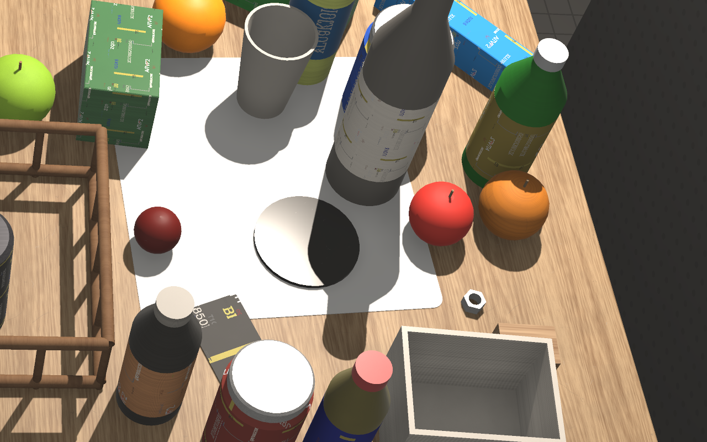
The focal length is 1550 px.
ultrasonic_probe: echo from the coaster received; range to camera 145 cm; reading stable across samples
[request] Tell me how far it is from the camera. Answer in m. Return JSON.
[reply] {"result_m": 1.45}
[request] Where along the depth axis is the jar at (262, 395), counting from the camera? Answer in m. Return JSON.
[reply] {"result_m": 1.21}
